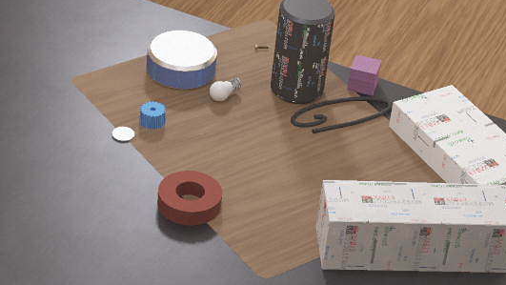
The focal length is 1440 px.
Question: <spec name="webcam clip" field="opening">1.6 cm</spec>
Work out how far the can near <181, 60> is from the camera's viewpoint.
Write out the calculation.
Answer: Physical size ≈ 8.3 cm
Endpoints: (147, 60), (215, 60)
Size in pixels = 215 - 147 = 68 px
Distance from the camera = focal length * physical size / size in pixels = 1440 * 8.3 / 68 = 175.8 cm
